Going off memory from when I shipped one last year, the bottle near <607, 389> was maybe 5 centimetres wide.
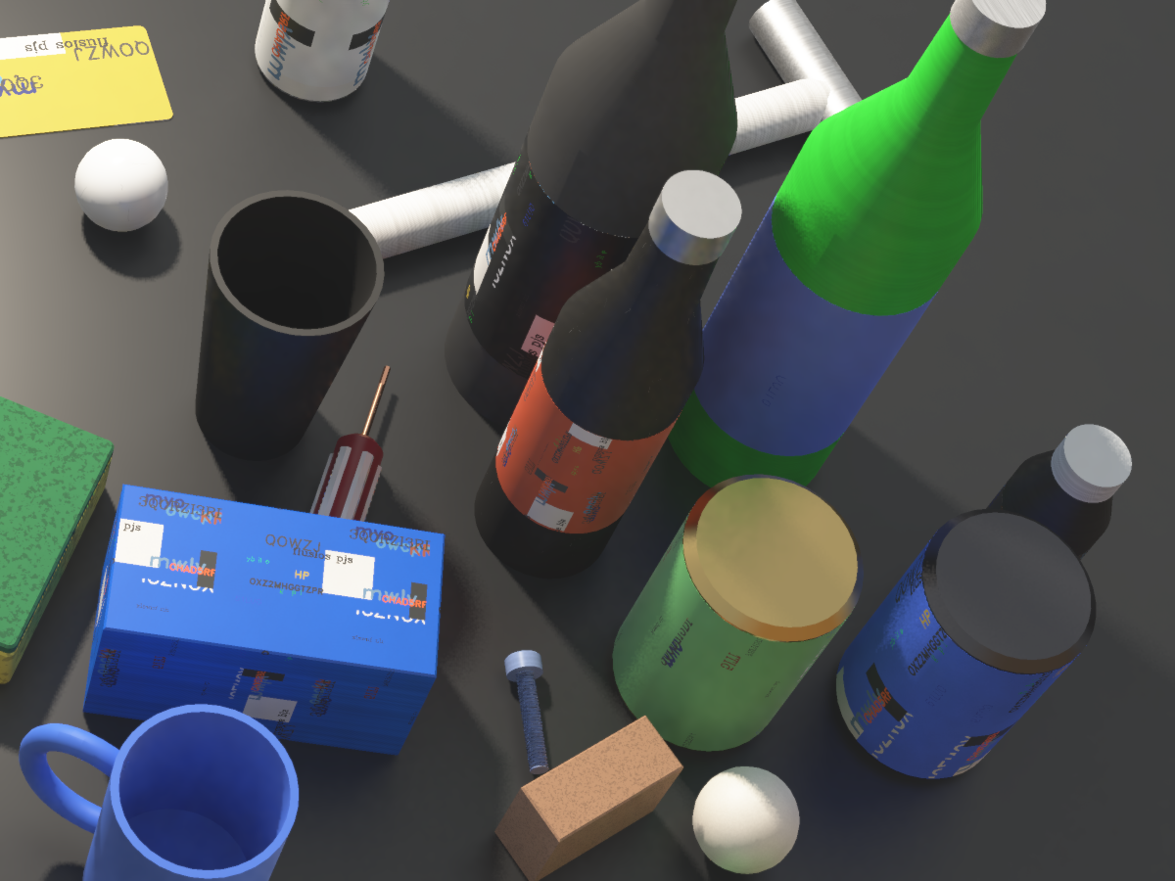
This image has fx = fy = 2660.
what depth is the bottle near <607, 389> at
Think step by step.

Actual size ~ 5.9 cm
Edge pixels: (548, 339), (683, 406)
Size in pixels = sqrt((683 - 548)**2 + (406 - 339)**2) = 151 px
Distance from the camera = focal length * actual size / size in pixels = 2660 * 5.9 / 151 = 103.9 cm
